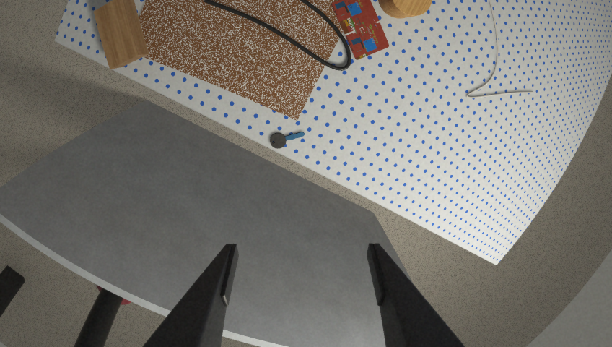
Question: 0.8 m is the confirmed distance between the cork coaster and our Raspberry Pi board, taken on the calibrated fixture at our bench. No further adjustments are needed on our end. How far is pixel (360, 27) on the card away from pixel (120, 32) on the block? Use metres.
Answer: 0.316 m

